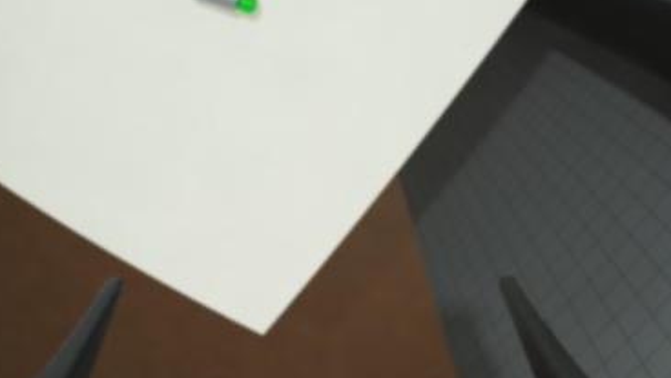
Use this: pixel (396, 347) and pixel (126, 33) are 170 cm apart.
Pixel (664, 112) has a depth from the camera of 70 cm.
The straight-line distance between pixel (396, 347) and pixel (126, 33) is 170 cm.
